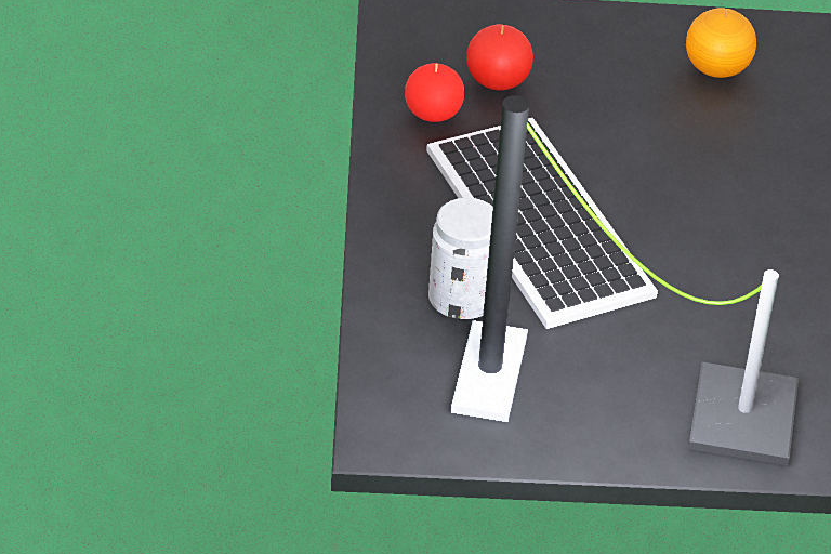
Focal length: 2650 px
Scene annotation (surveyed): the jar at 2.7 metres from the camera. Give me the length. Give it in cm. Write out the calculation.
Depth ≈ 270.0 cm (from the question)
Edge pixels: (454, 317), (464, 198)
Size in the image = √((464 − 454)² + (317 − 198)²) = 119 px
Real size = depth × size in the image ÷ focal length = 270.0 × 119 ÷ 2650 = 12.1 cm
